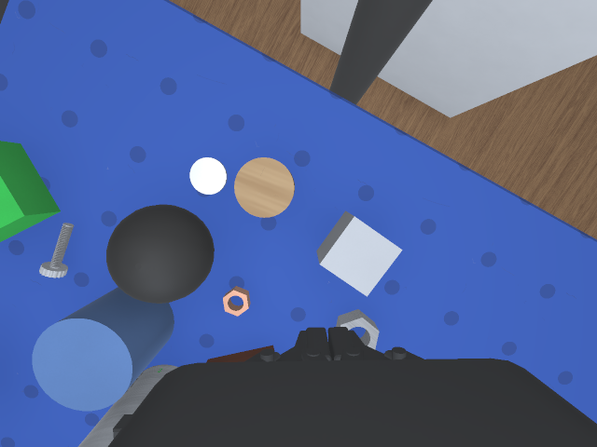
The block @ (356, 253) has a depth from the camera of 6.8 in.
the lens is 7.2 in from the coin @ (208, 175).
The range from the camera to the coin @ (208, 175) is 7.2 in.
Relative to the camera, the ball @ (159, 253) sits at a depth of 5.5 in.
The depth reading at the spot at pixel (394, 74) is 33.7 in.
